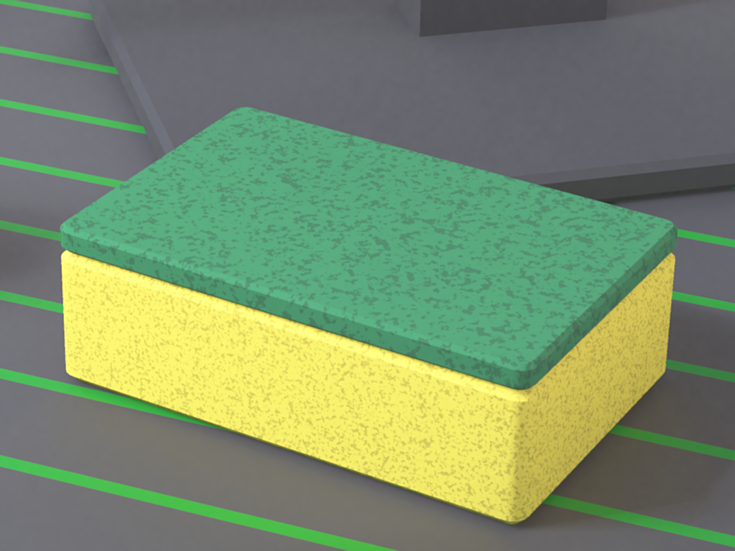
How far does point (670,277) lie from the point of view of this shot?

approximately 55.1 centimeters

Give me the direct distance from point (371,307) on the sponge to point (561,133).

approximately 15.4 centimeters

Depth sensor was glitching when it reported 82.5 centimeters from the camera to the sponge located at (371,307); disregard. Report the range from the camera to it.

approximately 51.4 centimeters

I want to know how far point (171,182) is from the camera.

approximately 56.1 centimeters

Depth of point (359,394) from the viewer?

approximately 51.8 centimeters

